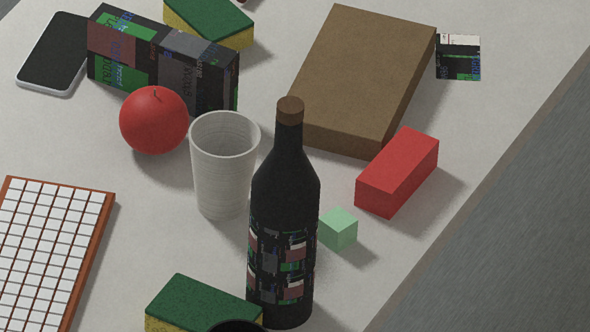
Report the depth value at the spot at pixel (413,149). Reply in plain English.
Roughly 441 cm from the viewpoint.
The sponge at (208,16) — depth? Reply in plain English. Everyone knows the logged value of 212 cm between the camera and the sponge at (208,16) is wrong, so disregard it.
Looks like 459 cm.
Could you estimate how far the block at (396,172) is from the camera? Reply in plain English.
Depth: 438 cm.
